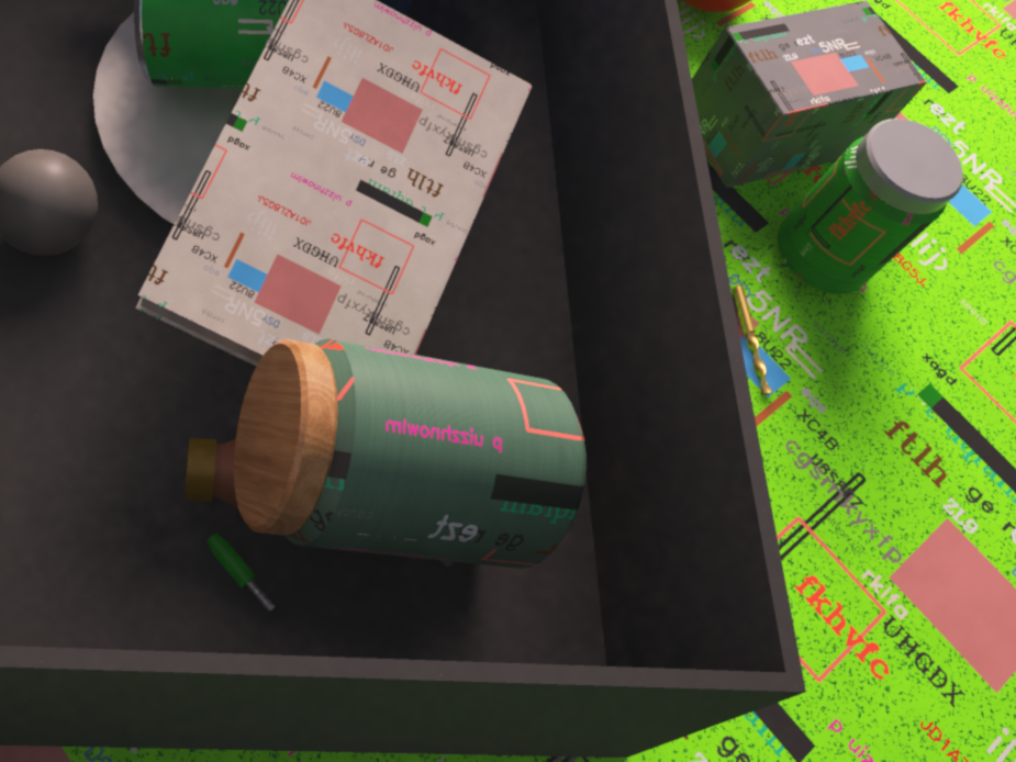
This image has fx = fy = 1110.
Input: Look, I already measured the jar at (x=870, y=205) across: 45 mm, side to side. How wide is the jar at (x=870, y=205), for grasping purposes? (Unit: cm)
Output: 4.5
